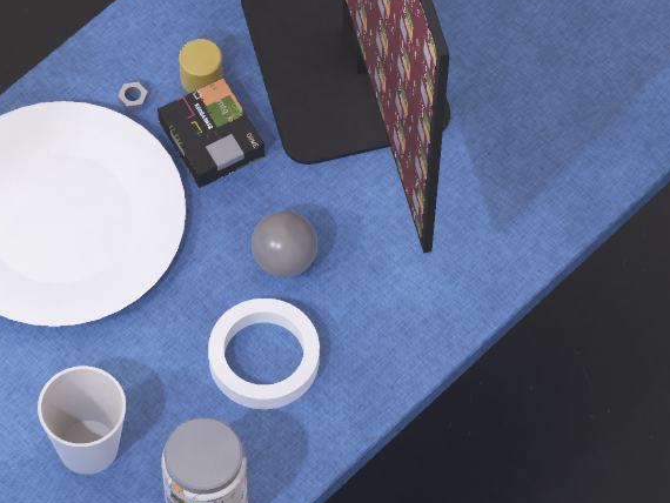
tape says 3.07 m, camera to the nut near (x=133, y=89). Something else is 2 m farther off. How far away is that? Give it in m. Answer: 5.07
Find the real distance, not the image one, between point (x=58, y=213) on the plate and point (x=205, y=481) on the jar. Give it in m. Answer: 0.41
